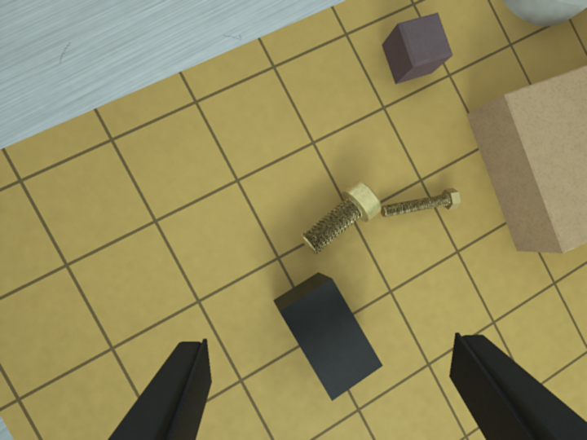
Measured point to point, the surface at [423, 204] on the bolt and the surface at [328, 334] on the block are 8.1 centimeters apart.
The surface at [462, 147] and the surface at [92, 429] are 22.5 centimeters apart.
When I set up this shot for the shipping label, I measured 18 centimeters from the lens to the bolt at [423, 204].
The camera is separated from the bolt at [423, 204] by 18 centimeters.
